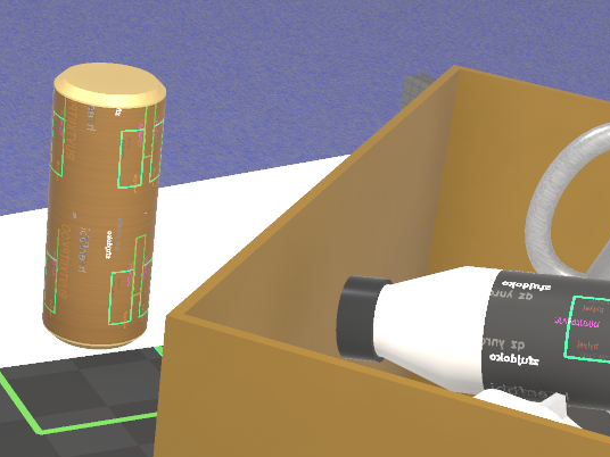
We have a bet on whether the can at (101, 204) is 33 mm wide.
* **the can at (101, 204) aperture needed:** 52 mm
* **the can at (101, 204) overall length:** 139 mm
